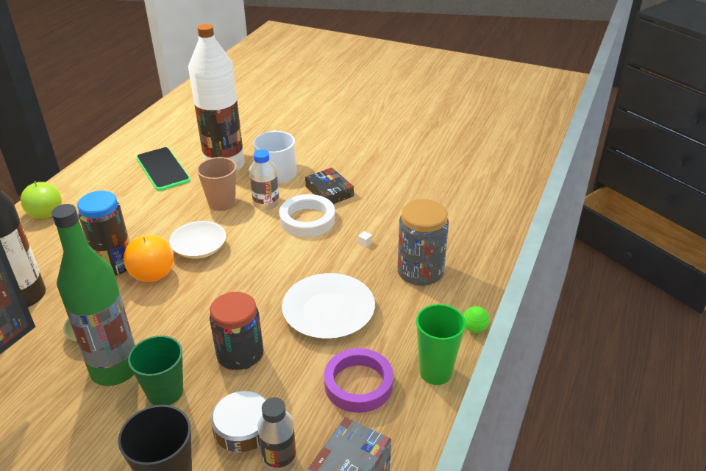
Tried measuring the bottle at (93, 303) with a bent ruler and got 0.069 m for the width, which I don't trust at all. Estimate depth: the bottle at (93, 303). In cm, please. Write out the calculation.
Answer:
Actual span ≈ 7.3 cm
Edges: (64, 303), (117, 284)
Apparent span = √((117 - 64)² + (303 - 284)²) = 56 px
Focal length ≈ 700 px
Depth = focal length × actual span / apparent span = 700 × 7.3 / 56 = 91.2 cm
